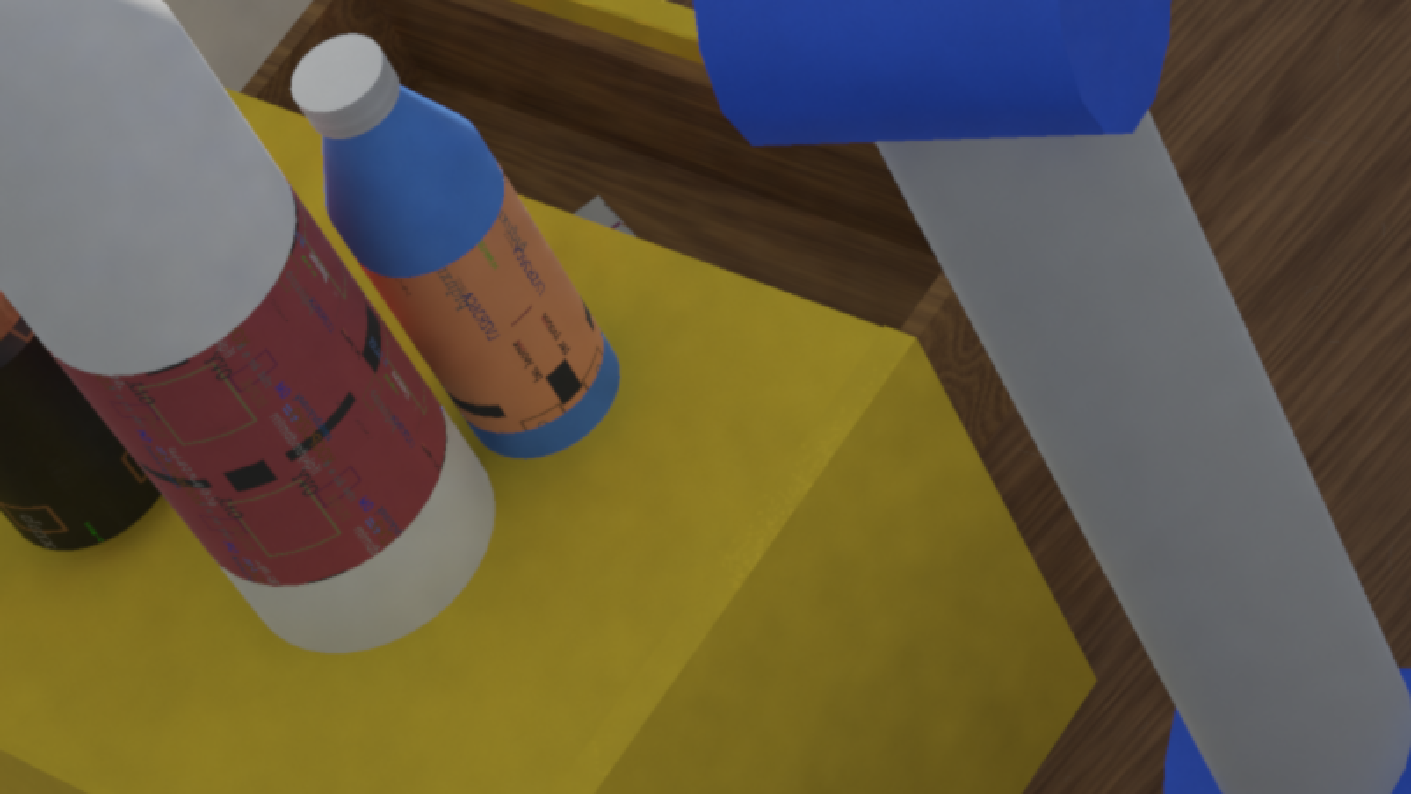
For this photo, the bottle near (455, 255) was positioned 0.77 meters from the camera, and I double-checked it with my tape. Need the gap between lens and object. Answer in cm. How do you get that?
Distance = 77.0 cm, as given
No estimate is needed, so the answer is 77.0 cm.
